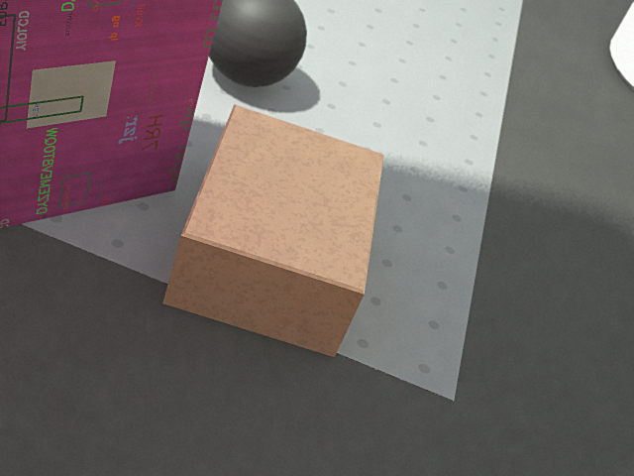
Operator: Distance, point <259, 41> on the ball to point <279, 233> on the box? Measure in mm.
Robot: 105 mm
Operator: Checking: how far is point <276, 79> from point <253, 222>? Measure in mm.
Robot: 109 mm
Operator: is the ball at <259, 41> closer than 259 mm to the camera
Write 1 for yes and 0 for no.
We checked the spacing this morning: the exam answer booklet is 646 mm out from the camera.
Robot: 0
